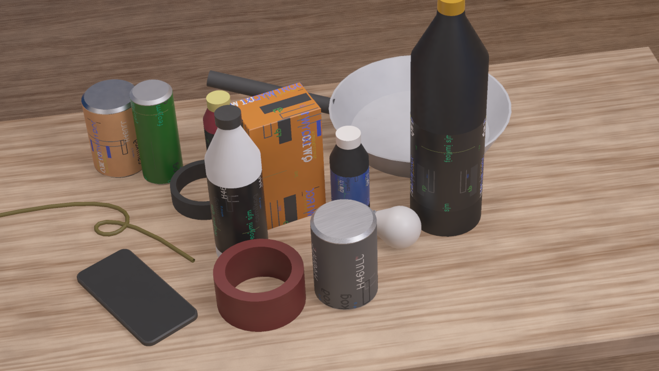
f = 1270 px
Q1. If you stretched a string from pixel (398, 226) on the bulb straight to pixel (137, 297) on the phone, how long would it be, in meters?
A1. About 0.31 m, straight-line.

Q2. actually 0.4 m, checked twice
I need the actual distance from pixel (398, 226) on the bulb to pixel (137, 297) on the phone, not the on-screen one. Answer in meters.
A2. I get 0.4 m.

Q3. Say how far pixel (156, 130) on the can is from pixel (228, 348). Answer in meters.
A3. I get 0.4 m.

